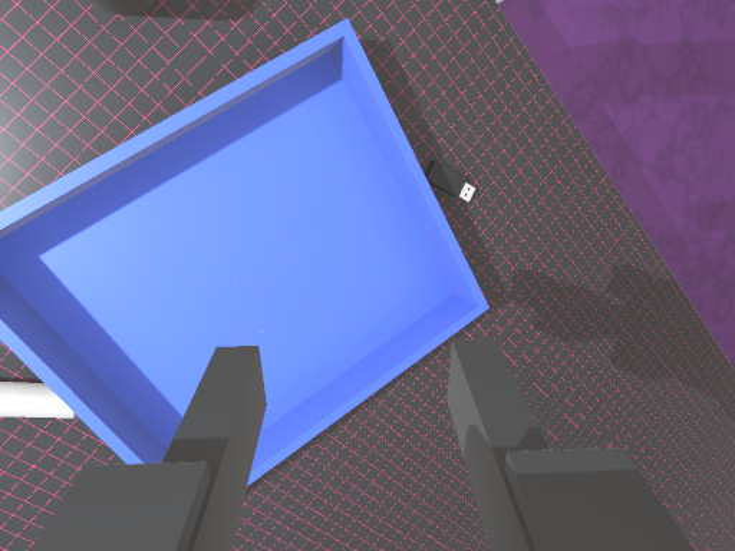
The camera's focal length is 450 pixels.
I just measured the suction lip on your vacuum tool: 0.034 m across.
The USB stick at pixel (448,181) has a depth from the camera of 0.35 m.
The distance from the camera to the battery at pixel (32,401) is 0.276 m.
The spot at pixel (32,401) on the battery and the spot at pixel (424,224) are 0.285 m apart.
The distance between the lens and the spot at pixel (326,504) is 0.386 m.
